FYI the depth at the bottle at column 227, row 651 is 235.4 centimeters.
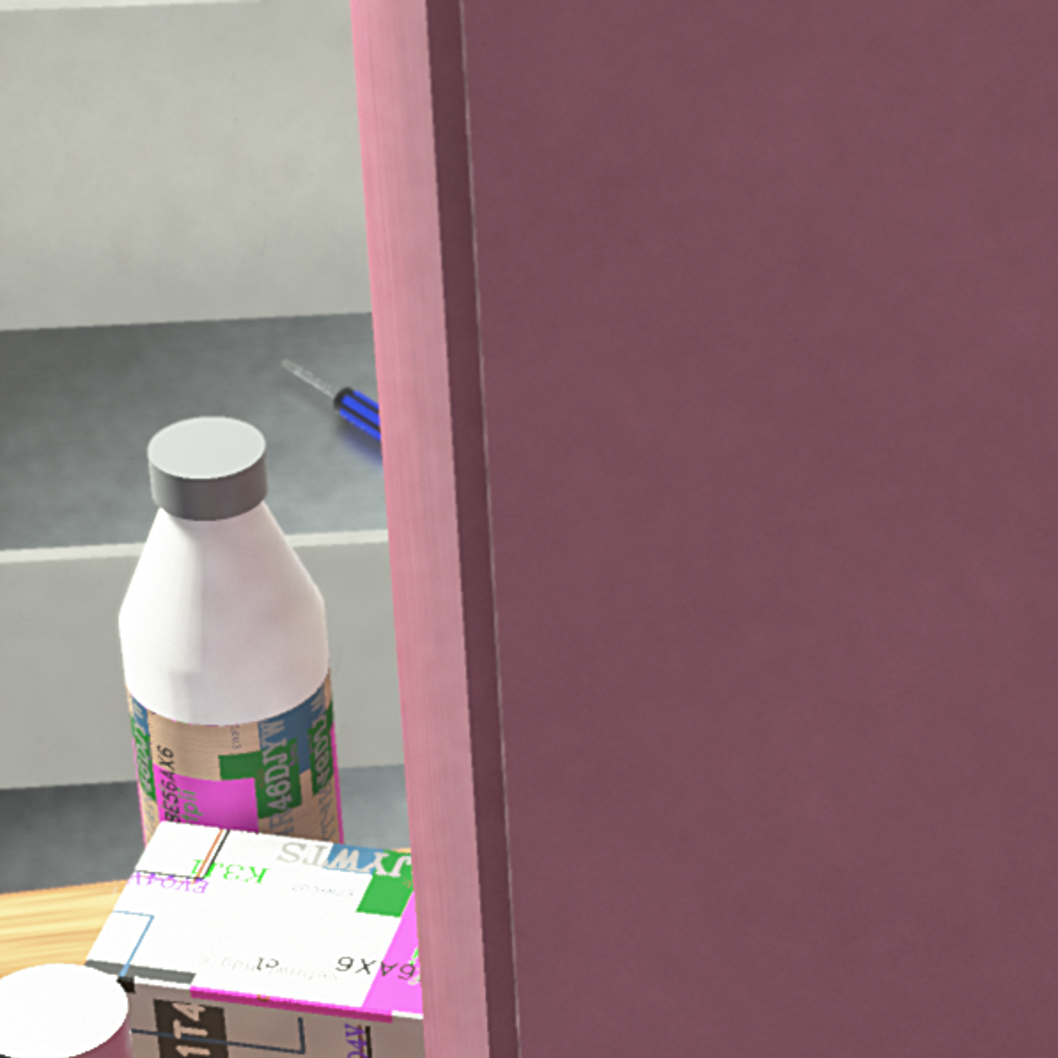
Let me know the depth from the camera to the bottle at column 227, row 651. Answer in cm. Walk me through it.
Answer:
Distance from the camera = 235.4 cm, as given
There's nothing to calculate: the depth is 235.4 cm.
